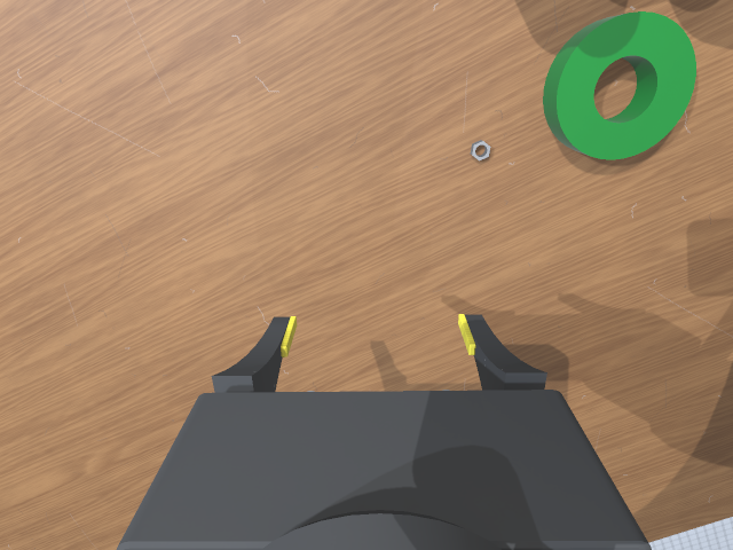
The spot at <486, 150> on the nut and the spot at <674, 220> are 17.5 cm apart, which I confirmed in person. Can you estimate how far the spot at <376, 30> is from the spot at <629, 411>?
43.1 cm
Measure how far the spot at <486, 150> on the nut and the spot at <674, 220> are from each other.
17.5 cm
